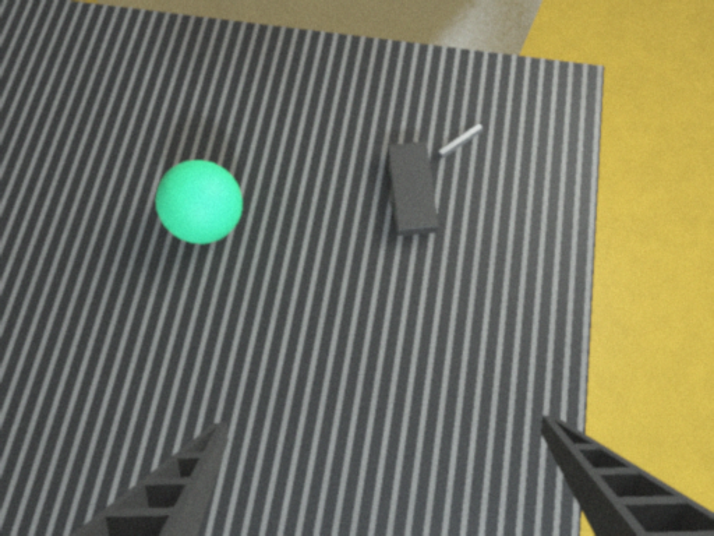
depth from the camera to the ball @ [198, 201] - 36 cm
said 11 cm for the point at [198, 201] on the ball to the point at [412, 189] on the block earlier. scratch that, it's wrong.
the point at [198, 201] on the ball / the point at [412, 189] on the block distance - 17 cm
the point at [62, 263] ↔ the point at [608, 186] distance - 143 cm
